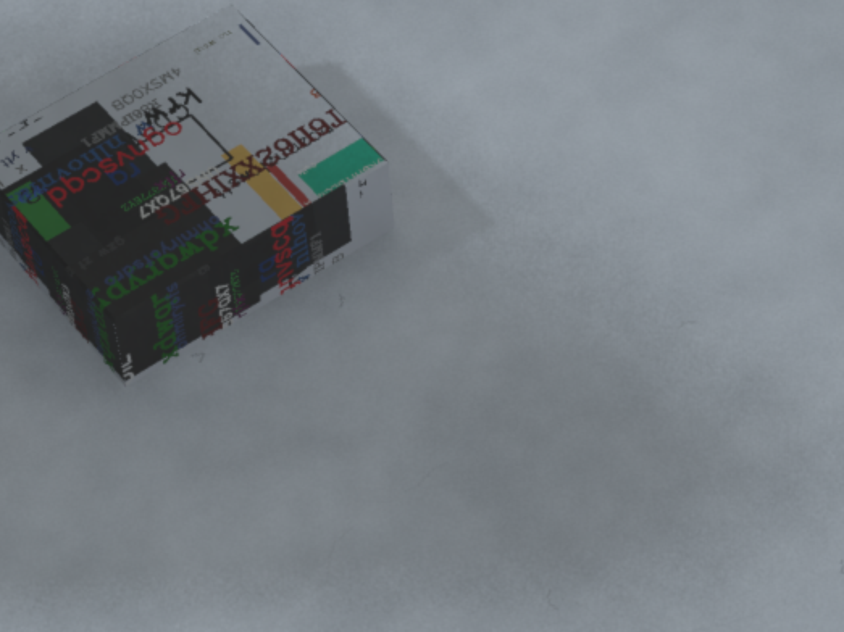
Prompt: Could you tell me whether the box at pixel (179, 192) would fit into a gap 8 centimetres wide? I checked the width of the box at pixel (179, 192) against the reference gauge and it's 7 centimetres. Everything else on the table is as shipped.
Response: Yes

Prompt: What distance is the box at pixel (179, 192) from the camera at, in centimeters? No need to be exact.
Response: The distance from the camera to the box at pixel (179, 192) is 74 centimetres.

